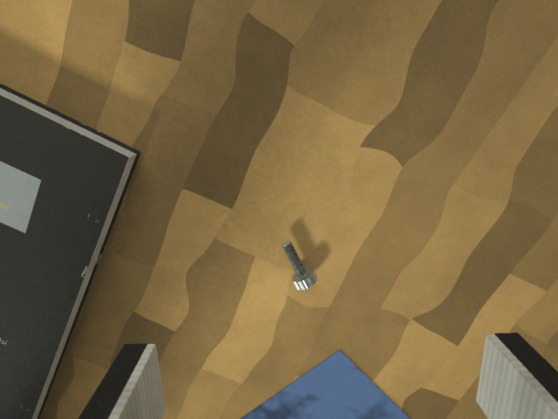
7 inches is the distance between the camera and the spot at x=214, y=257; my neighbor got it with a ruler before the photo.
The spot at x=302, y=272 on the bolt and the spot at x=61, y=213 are 4 inches apart.
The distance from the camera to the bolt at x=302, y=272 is 7 inches.
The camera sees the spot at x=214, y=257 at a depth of 7 inches.
